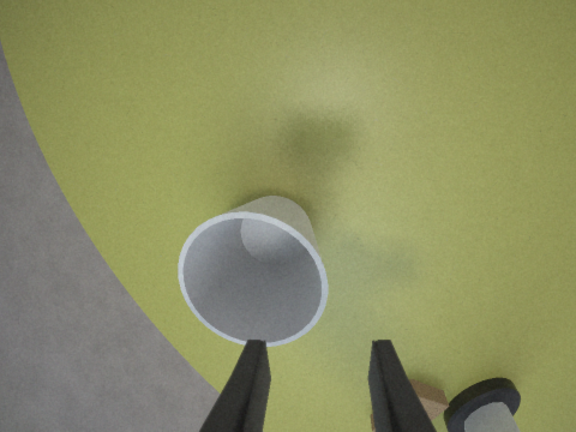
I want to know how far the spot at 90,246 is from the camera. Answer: roughly 643 millimeters
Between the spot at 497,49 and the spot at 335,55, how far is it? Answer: roughly 119 millimeters
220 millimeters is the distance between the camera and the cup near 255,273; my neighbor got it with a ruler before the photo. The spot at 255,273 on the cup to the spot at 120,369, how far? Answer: roughly 528 millimeters
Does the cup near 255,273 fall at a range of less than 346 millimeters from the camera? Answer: yes
